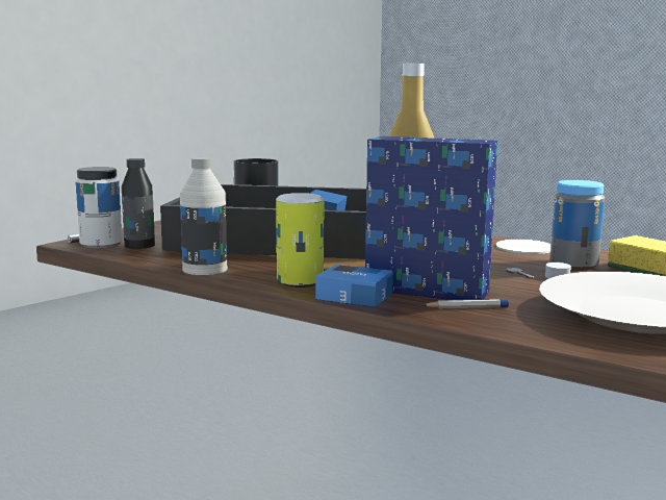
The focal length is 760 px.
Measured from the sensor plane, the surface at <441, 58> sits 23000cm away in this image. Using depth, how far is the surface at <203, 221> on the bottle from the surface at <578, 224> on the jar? Looks like 55.2cm.
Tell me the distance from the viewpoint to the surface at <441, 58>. It looks closer to 494.8cm, so I'd double-check that 23000cm.
